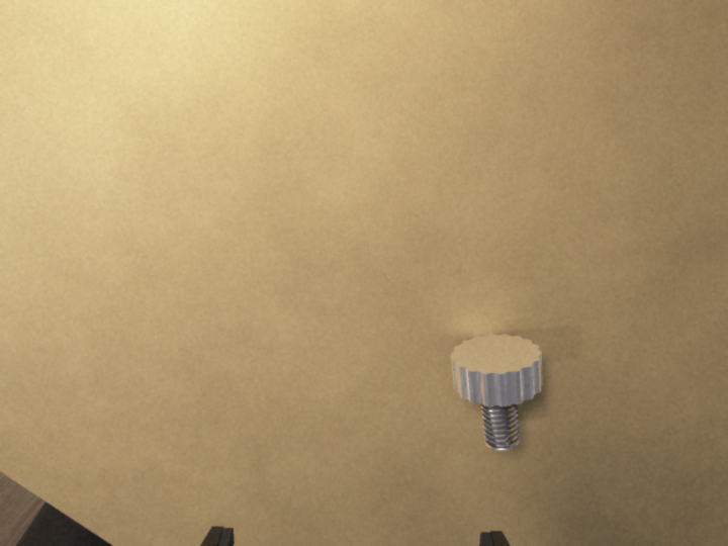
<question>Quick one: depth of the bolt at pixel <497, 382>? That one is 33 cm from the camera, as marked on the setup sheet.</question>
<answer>The stated value is 33 cm.</answer>
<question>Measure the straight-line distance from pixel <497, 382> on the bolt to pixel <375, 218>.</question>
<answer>11.5 cm</answer>
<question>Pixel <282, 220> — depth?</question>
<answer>Depth: 34.8 cm.</answer>
